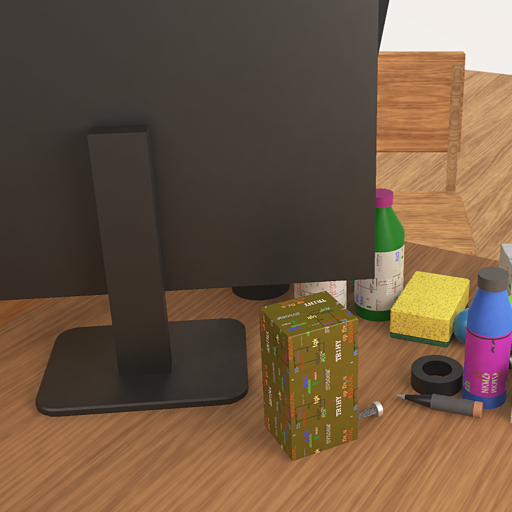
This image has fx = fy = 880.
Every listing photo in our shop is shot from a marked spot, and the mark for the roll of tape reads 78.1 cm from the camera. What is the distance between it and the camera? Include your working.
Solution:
Depth ~ 78.1 cm (given)
There's nothing to calculate: the depth is 78.1 cm.
